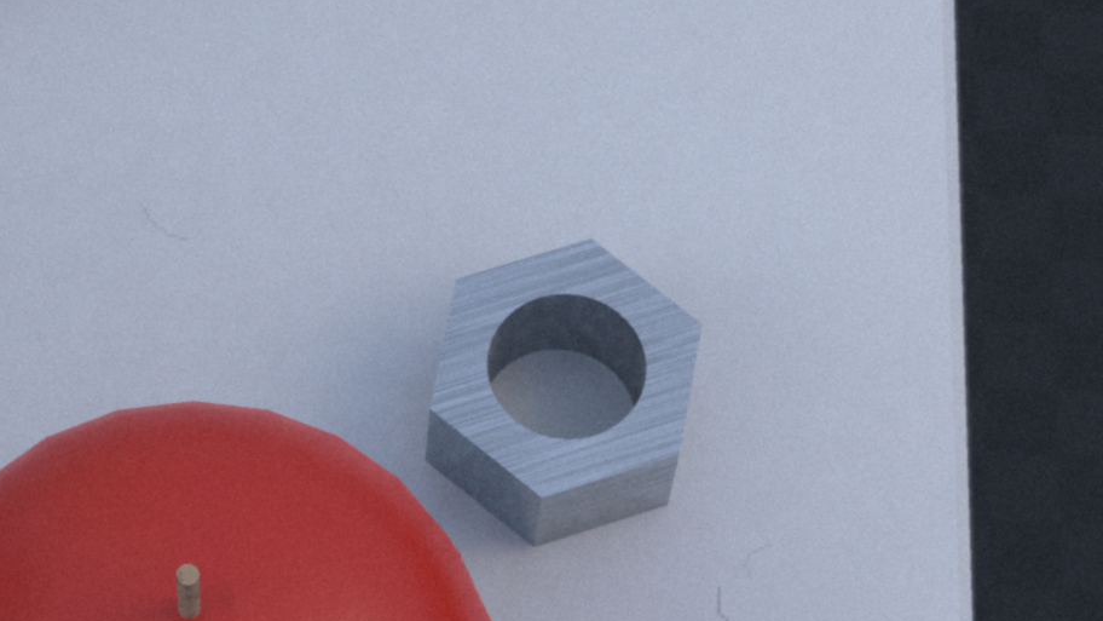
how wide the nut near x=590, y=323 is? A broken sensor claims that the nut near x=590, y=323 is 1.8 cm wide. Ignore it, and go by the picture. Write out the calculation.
Distance ≈ 54.1 cm
Edges: (438, 367), (684, 417)
Apparent span = √((684 - 438)² + (417 - 367)²) = 251 px
Focal length ≈ 4260 px
Real span = distance · apparent span / focal length = 54.1 · 251 / 4260 = 3.2 cm
